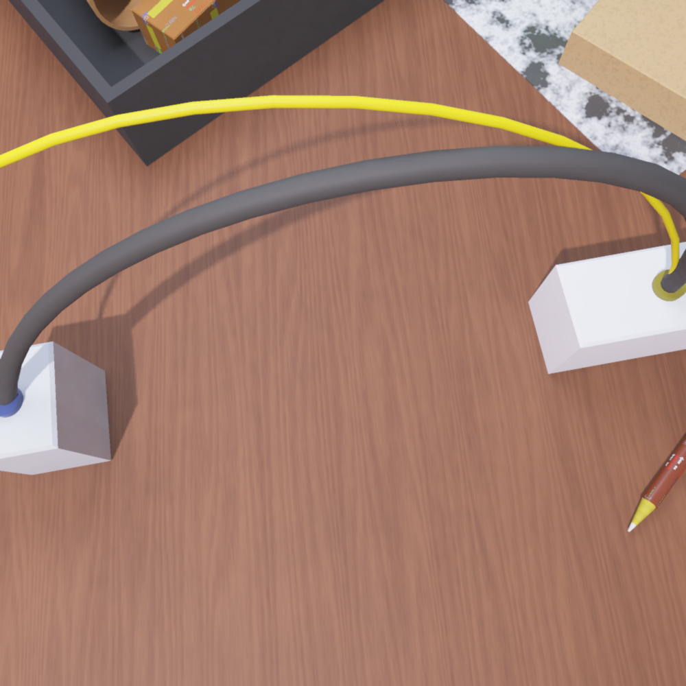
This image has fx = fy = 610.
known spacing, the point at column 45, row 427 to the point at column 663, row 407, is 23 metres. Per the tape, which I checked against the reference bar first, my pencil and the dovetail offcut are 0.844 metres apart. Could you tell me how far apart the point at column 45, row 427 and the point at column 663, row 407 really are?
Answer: 23 metres can't be right. It looks like about 0.385 metres.
